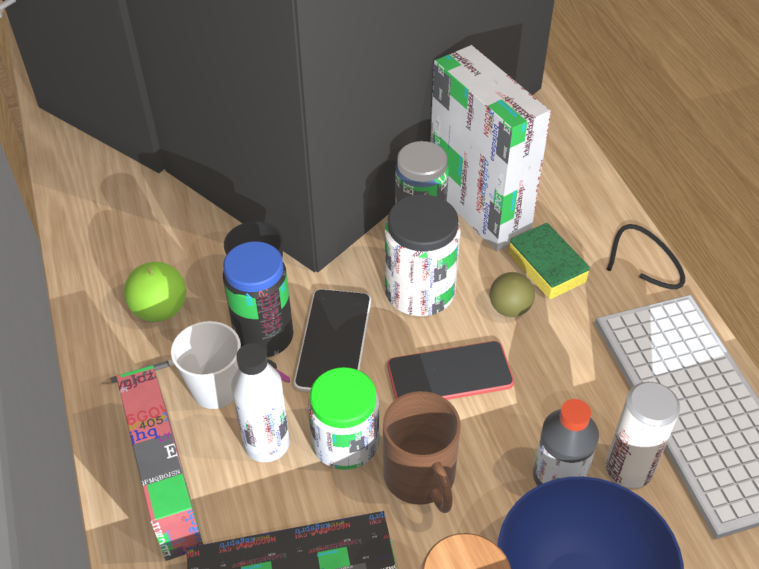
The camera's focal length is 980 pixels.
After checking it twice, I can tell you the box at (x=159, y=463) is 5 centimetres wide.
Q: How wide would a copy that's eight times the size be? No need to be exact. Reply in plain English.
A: Going by the figure you gave, it's 40 centimetres.
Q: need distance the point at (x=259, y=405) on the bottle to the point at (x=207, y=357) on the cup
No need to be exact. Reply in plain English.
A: It comes to 20 centimetres.
